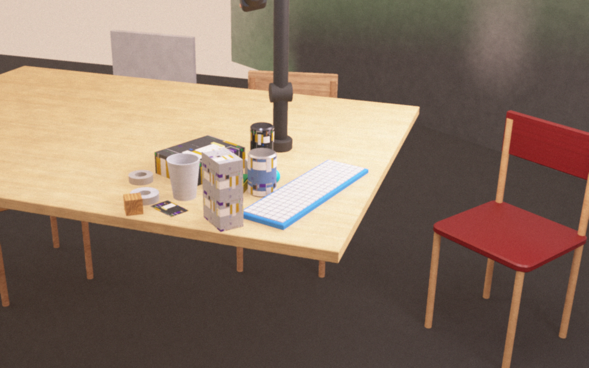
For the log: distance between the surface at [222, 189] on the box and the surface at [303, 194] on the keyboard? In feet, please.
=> 0.9 feet.
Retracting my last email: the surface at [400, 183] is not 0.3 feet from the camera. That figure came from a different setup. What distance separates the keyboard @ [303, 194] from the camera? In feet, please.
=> 6.1 feet.
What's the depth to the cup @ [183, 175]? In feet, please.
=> 6 feet.
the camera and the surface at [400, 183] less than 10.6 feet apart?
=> Nope.
